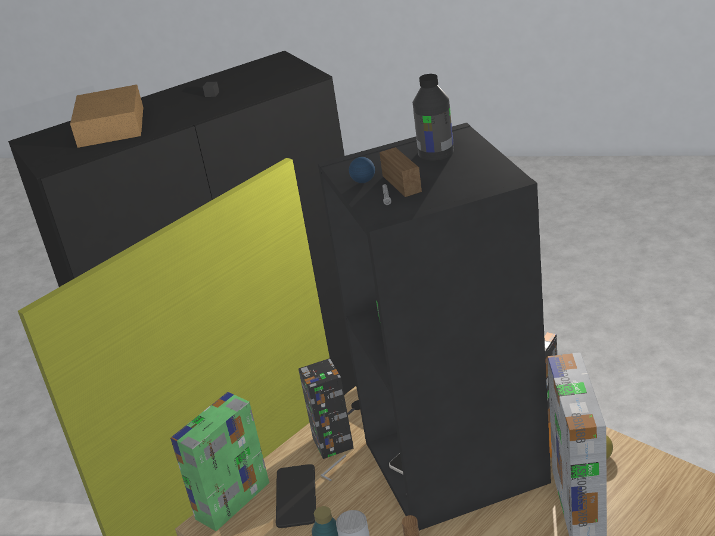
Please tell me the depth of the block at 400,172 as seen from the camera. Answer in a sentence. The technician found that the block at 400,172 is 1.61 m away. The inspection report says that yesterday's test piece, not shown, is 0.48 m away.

It's 1.61 m away.

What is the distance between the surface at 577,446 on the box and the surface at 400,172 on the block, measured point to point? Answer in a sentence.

It comes to 0.53 m.

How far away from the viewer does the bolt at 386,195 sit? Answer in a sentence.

That's 1.62 m.

